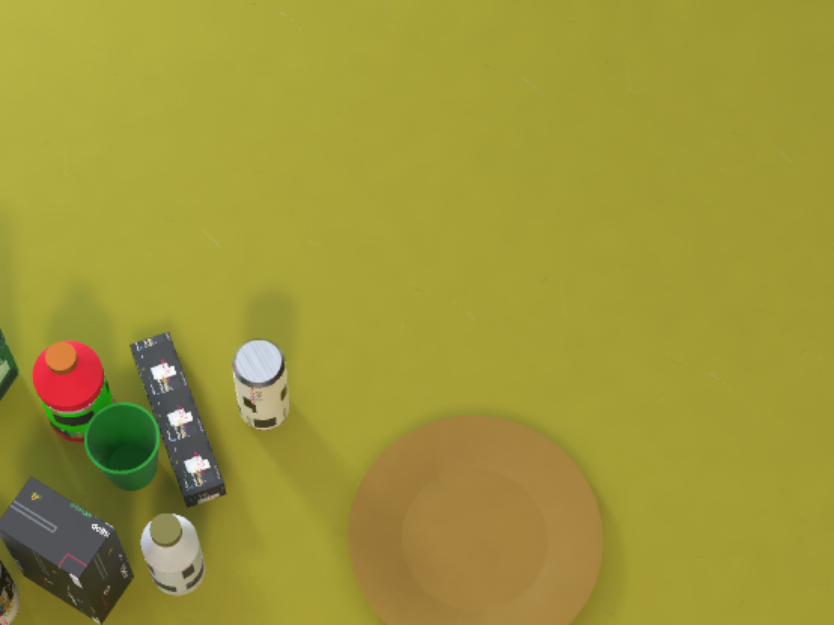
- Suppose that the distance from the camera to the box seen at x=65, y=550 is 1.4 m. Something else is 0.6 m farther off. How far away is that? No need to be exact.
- 2 m
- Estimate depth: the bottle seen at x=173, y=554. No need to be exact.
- 1.4 m
